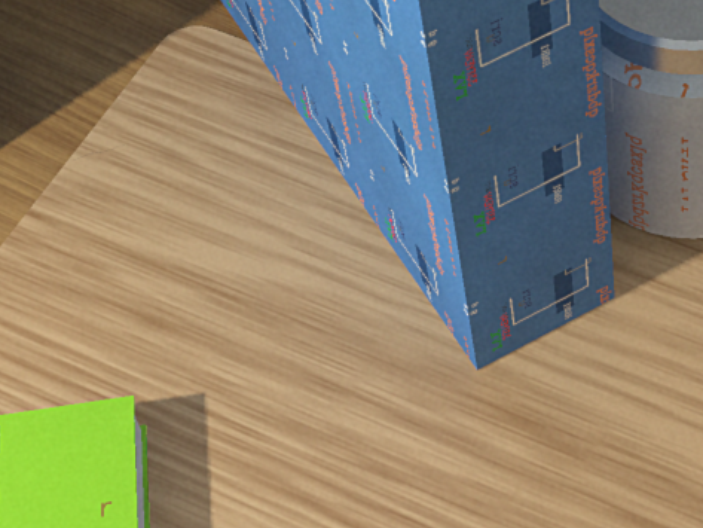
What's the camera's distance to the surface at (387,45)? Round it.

58 cm

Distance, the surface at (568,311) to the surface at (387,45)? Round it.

13 cm

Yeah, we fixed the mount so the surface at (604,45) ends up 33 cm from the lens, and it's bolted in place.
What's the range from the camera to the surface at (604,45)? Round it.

33 cm

